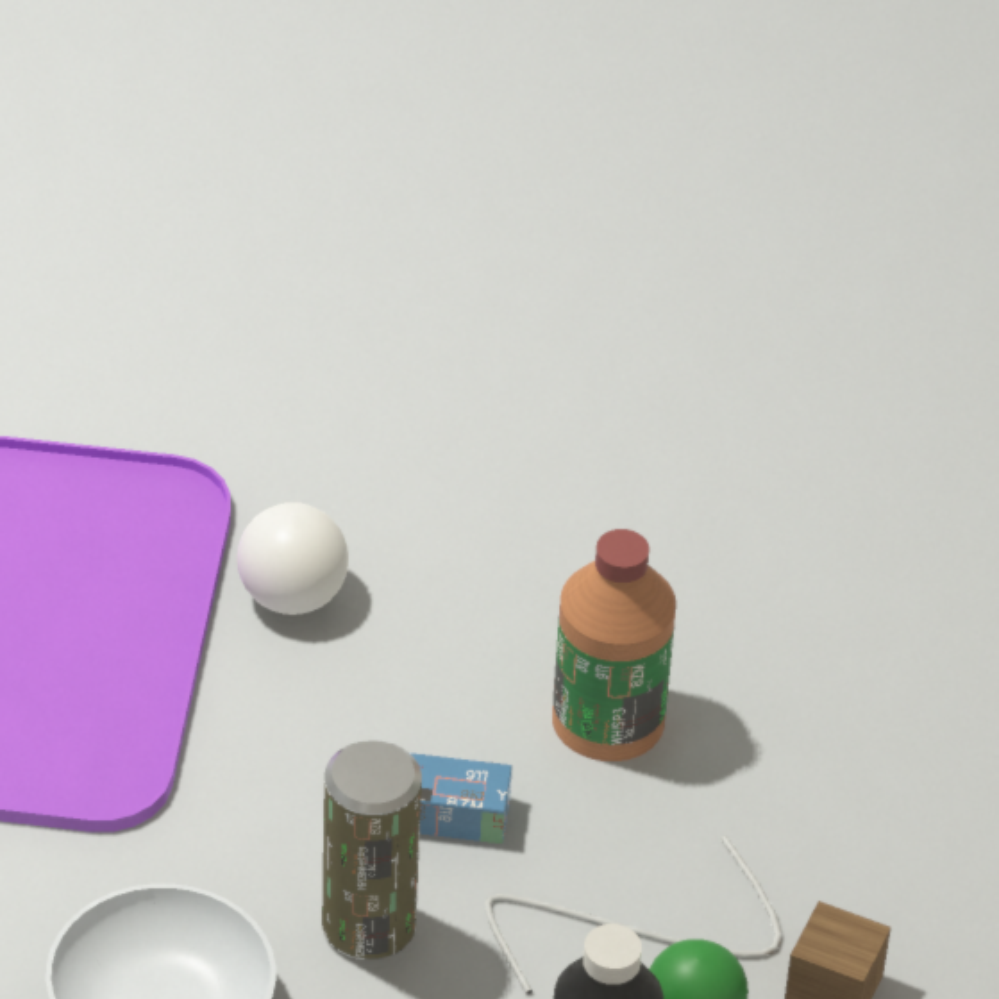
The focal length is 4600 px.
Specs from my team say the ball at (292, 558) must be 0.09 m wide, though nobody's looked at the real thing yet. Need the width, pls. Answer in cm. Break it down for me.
Distance ≈ 273.0 cm
Edges: (238, 558), (347, 558)
Apparent size = 347 - 238 = 109 px
True size = distance · apparent size / focal length = 273.0 · 109 / 4600 = 6.5 cm
